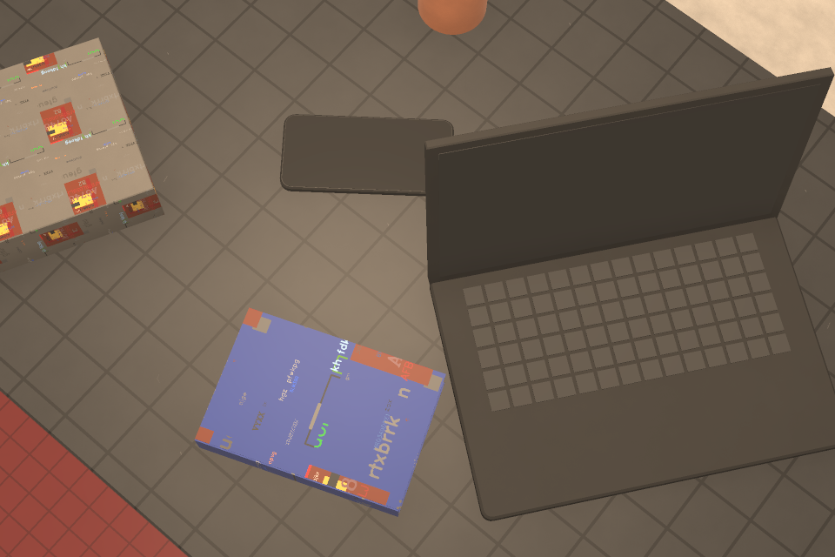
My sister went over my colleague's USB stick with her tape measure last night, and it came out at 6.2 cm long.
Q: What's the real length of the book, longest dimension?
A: Approx. 17.6 cm.
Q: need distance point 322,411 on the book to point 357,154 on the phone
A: Approx. 24.5 cm.
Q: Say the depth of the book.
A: Approx. 103.6 cm.
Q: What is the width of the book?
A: Approx. 12.3 cm.
